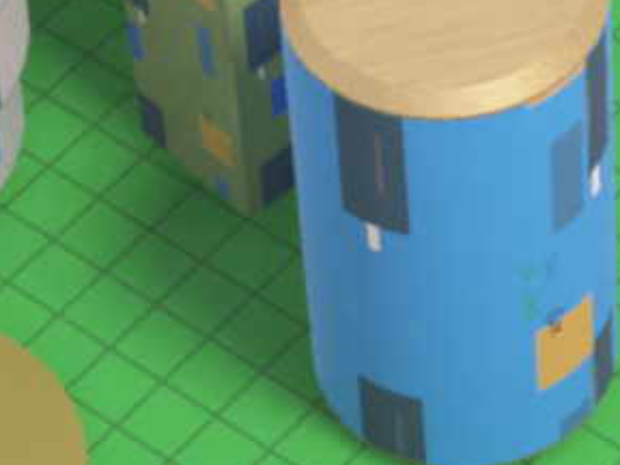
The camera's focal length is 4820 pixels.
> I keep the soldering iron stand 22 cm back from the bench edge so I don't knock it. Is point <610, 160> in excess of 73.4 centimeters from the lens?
Yep
